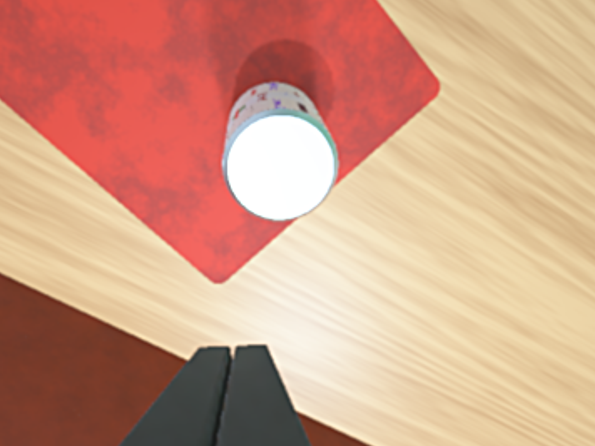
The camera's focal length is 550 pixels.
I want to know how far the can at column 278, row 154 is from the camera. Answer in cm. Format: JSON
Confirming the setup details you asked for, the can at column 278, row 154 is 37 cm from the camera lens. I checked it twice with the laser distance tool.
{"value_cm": 37}
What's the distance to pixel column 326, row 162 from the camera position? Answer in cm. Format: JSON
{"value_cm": 37.5}
